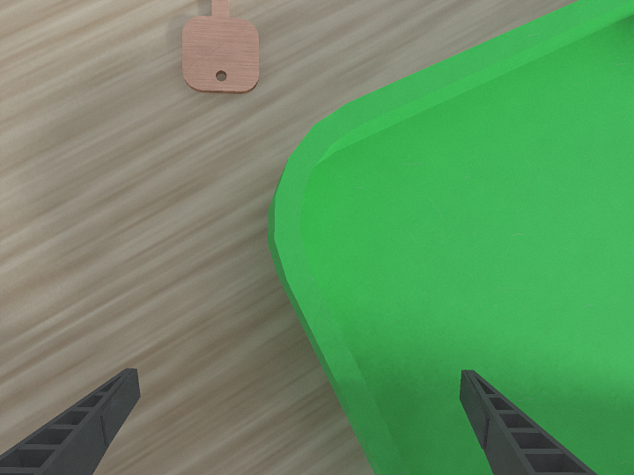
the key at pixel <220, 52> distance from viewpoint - 17 cm
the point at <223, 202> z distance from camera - 17 cm
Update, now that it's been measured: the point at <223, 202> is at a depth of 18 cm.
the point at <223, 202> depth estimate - 18 cm
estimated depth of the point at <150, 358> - 17 cm
